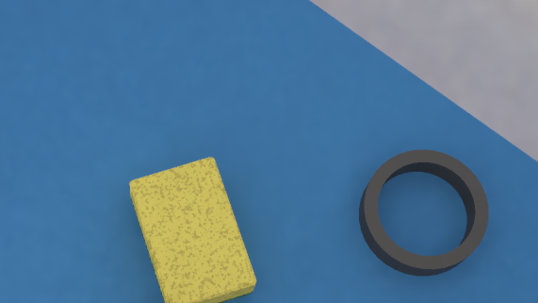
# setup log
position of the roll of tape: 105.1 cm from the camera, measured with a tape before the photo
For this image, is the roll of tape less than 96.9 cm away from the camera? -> No.
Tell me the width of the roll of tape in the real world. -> In reality, the roll of tape is 11.6 cm wide.
